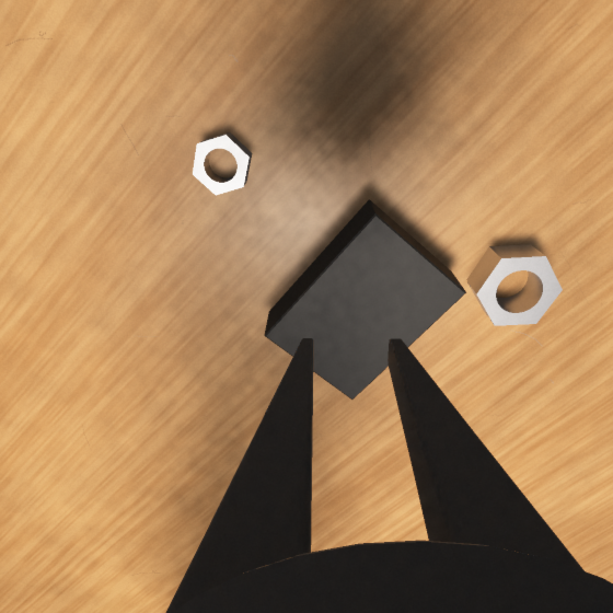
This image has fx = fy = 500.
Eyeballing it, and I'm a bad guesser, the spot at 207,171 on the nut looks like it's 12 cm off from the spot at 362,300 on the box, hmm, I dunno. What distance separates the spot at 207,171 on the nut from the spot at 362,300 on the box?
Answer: About 10.1 cm
